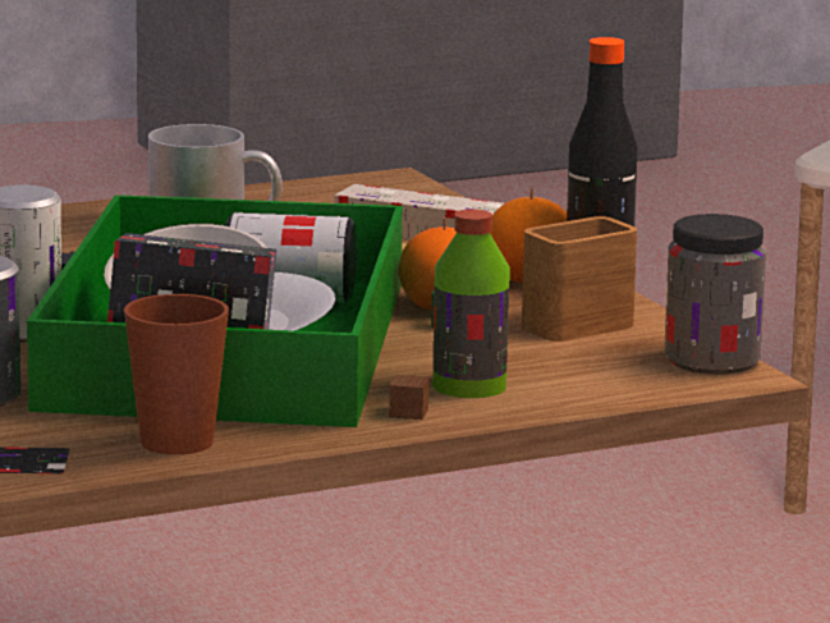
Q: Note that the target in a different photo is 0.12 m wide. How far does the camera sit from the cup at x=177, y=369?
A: 2.26 m
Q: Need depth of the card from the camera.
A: 2.27 m
